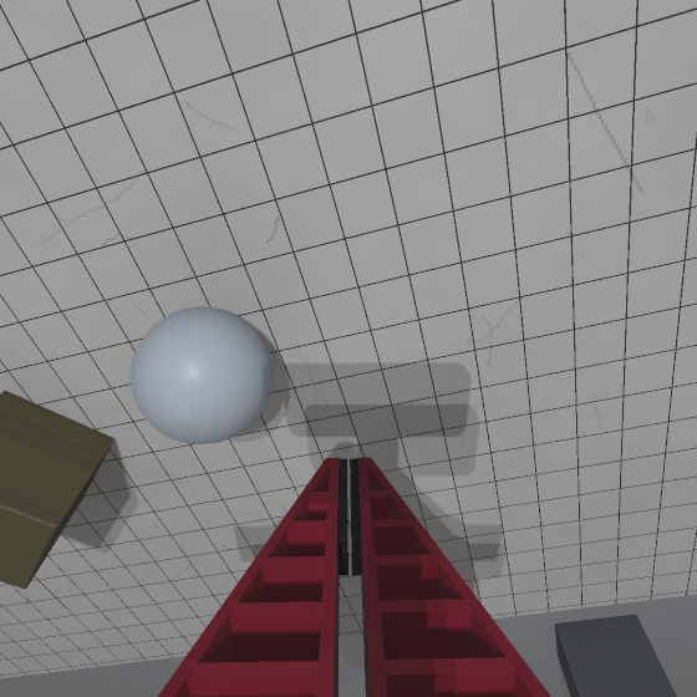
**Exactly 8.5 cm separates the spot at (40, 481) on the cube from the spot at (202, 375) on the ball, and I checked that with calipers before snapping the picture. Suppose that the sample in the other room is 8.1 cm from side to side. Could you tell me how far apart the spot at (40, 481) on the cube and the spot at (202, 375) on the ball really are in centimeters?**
8.5 cm

